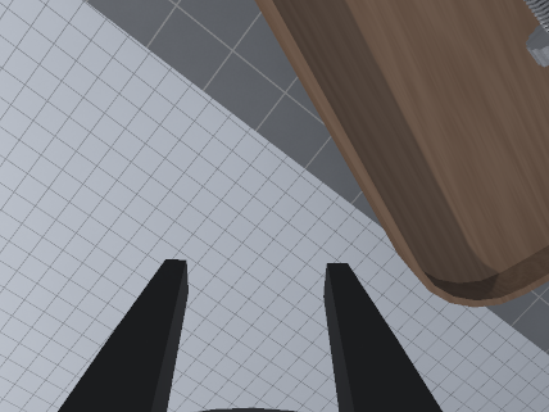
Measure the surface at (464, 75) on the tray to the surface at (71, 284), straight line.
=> 195mm.
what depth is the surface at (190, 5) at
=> 205mm.
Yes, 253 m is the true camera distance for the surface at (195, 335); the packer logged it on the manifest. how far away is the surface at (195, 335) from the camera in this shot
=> I think there's been a mix-up: it looks like 253mm, not 253 m.
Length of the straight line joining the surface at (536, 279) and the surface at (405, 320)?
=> 62mm.
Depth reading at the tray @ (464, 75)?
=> 224mm.
